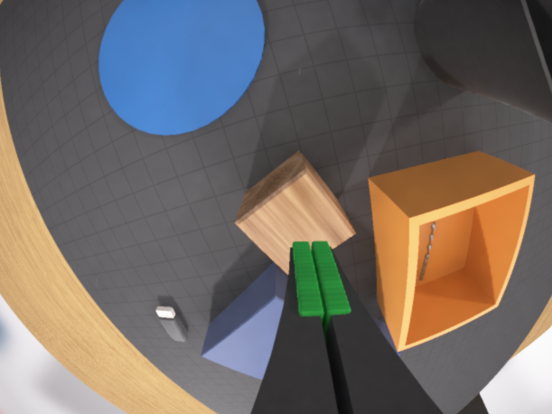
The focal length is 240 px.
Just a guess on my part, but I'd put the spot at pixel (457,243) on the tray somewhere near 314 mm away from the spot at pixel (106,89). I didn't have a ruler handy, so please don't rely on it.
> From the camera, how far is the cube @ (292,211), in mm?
95 mm
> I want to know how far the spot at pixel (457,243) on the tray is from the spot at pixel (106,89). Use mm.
253 mm
